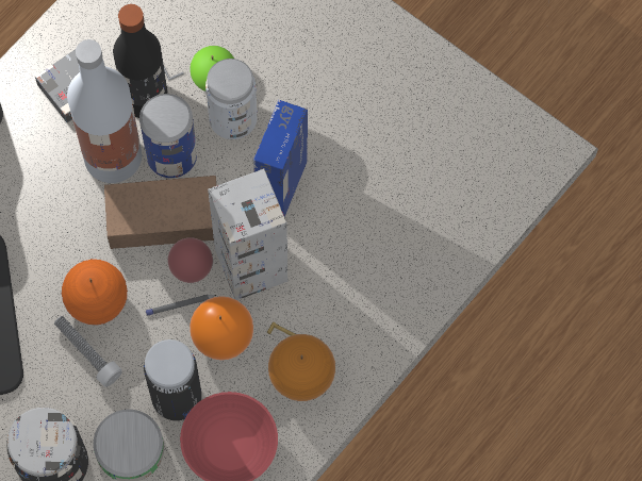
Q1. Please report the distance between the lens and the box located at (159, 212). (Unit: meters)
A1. 2.33

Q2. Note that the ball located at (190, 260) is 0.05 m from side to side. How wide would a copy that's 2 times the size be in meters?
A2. 0.1

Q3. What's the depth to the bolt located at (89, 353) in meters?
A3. 2.12

